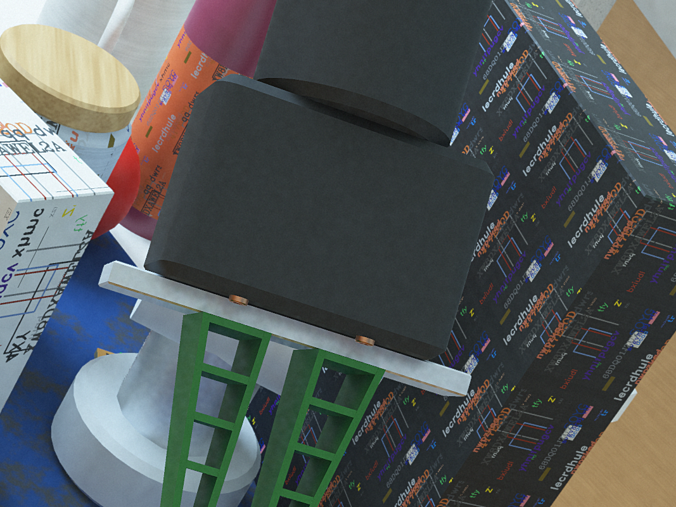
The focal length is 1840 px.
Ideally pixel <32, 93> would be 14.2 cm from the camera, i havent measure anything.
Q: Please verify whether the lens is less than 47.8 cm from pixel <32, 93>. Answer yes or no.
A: No
